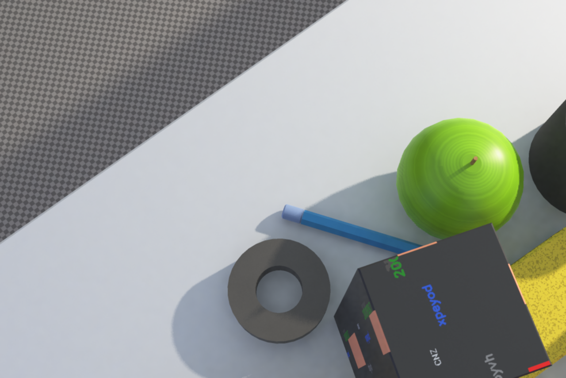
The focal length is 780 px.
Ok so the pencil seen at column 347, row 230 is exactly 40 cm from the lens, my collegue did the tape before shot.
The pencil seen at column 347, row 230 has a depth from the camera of 40 cm.
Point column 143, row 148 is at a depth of 42 cm.
